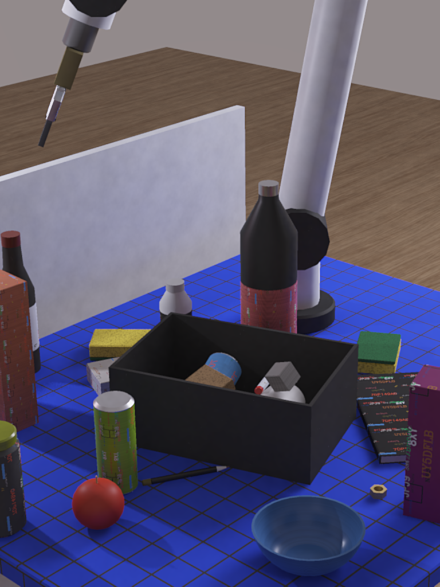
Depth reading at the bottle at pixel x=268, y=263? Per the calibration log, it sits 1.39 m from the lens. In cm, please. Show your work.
Depth = 139.0 cm (from the question)
No estimate is needed, so the answer is 139.0 cm.
